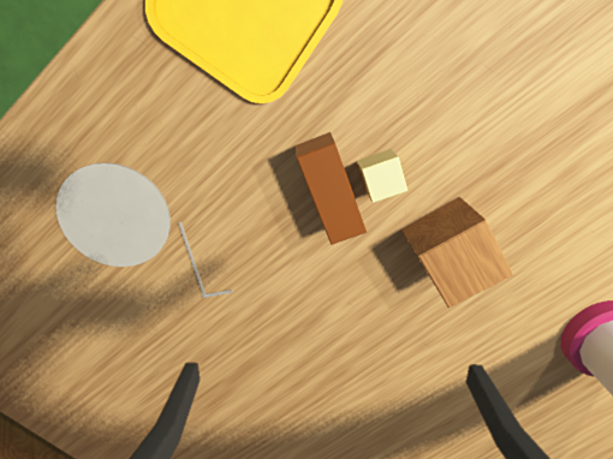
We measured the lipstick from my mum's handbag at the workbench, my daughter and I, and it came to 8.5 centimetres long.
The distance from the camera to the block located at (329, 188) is 34.2 centimetres.
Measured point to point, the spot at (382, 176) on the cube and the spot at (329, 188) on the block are 4.9 centimetres apart.
